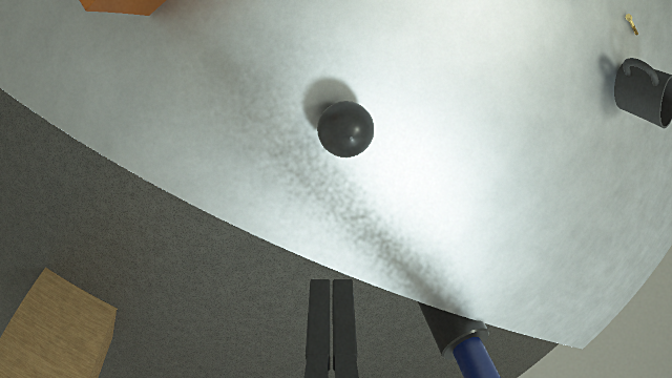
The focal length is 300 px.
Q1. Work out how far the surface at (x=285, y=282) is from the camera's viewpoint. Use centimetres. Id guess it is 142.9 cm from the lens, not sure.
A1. ~153.2 centimetres

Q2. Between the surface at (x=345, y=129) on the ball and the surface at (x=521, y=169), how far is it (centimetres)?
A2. ~22.1 centimetres

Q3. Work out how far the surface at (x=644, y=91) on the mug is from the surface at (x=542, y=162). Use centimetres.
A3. ~17.8 centimetres

